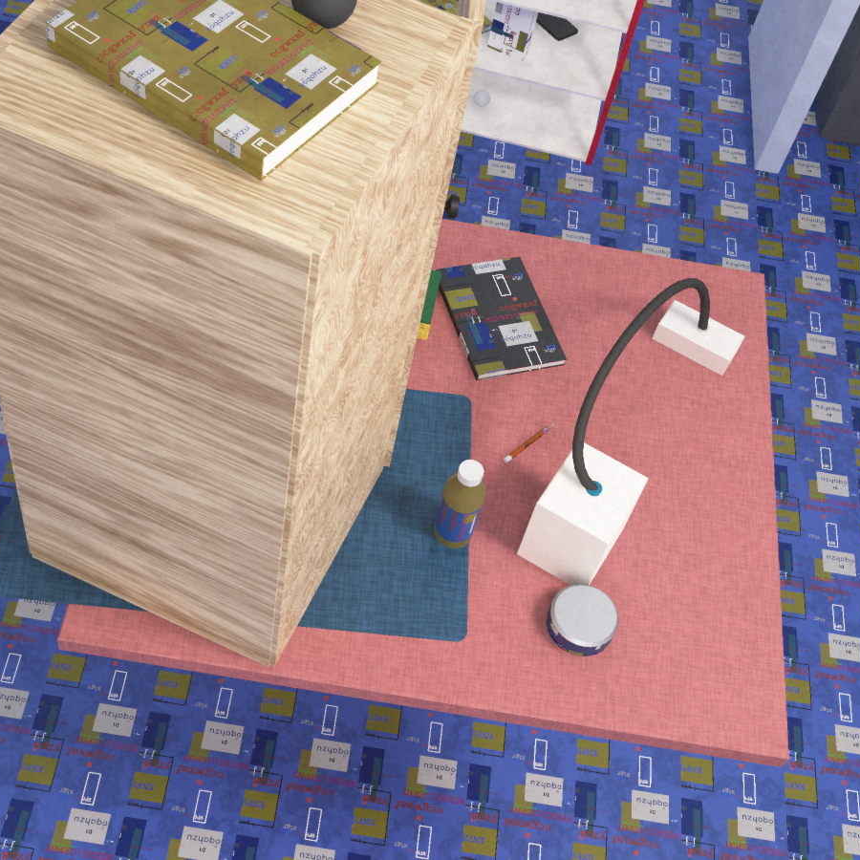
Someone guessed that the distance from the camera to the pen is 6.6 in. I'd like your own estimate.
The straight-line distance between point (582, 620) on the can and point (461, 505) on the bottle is 8 in.
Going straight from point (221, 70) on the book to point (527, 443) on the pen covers 33.9 in.
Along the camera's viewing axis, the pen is 71.9 in out.
